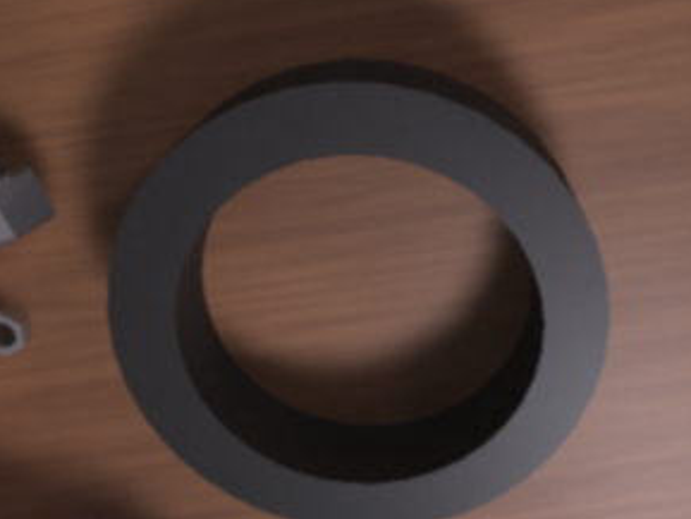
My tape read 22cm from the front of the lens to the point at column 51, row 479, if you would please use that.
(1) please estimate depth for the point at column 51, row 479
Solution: 22cm.
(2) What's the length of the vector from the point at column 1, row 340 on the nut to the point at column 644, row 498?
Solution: Approx. 16cm.
